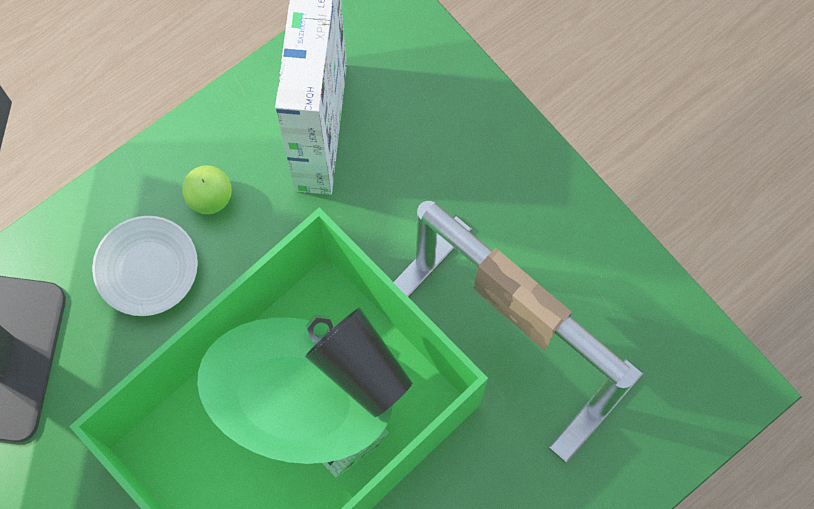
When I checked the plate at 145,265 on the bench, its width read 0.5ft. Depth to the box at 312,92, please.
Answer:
5.3ft
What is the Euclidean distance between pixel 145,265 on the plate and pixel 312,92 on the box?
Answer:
1.4ft
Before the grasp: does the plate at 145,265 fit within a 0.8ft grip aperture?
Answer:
yes
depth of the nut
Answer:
5.6ft
